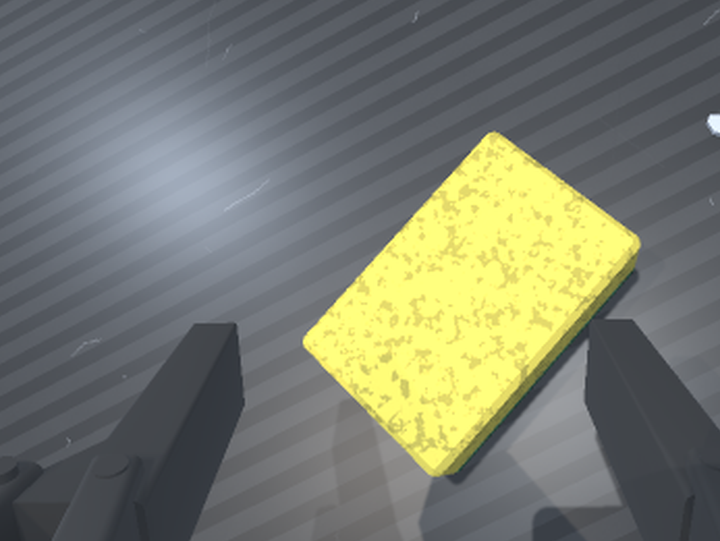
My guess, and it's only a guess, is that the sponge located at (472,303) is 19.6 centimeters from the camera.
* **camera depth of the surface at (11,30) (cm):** 32
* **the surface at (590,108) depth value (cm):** 23.1
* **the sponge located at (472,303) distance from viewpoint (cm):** 19.5
